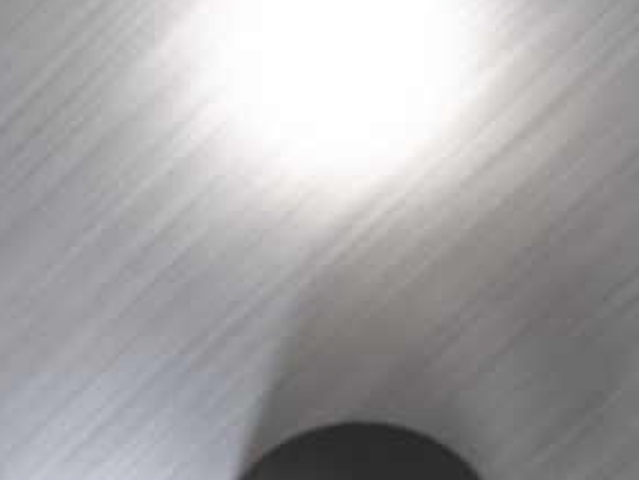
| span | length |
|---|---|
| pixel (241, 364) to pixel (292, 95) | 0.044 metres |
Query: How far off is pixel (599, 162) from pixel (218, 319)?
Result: 0.065 metres
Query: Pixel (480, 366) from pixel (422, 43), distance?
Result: 0.053 metres
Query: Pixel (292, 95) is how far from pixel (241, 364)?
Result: 0.044 metres
